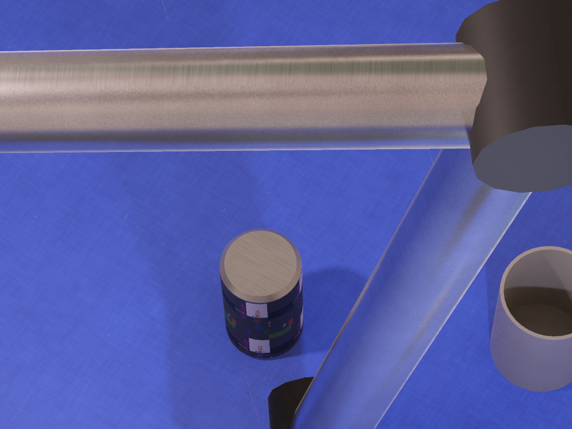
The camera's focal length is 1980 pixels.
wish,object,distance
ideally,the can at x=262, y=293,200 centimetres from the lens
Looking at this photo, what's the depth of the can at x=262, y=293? ~157.2 centimetres
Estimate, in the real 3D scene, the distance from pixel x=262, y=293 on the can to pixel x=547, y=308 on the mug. ~26.9 centimetres
